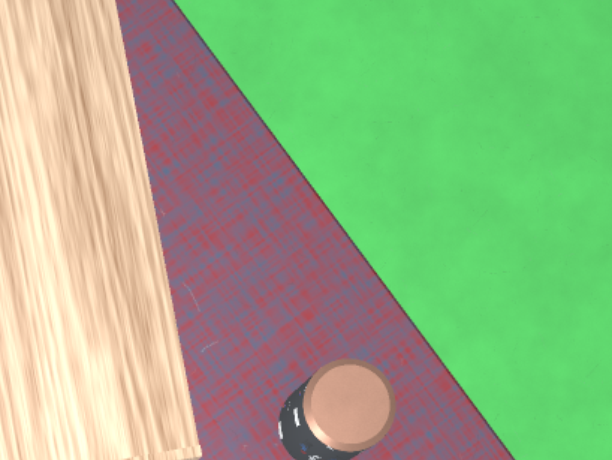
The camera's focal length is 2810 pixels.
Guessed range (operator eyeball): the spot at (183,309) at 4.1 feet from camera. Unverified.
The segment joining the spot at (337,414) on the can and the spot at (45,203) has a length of 0.8 feet.
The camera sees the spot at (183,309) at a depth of 5.7 feet.
